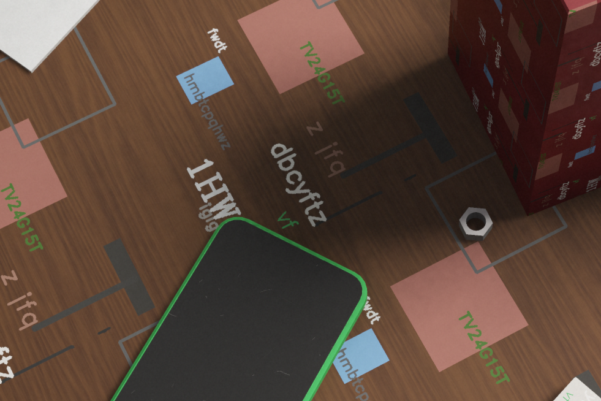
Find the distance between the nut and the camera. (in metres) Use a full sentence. The range from the camera to the nut is 0.677 meters.
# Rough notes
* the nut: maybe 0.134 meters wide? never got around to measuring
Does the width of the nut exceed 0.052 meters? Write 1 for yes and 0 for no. 0
